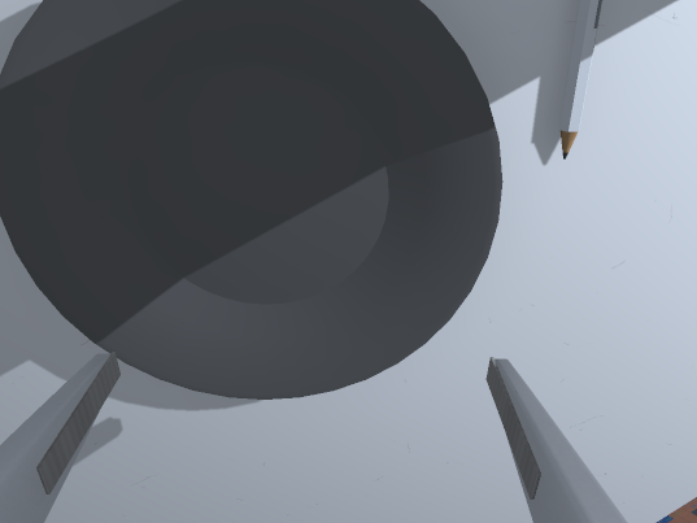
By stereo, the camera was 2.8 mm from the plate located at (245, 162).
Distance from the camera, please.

About 180 mm, going by the photo. Is 2.8 mm a typo?

